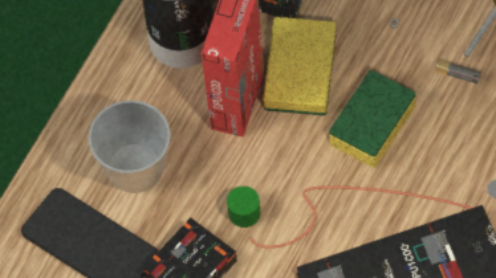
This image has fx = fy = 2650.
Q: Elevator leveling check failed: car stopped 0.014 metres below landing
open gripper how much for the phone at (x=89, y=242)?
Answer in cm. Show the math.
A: Distance ≈ 290.1 cm
Opposite edges: (72, 268), (105, 216)
Apparent span = √((105 - 72)² + (268 - 216)²) = 62 px
Real span = distance · apparent span / focal length = 290.1 · 62 / 2650 = 6.8 cm
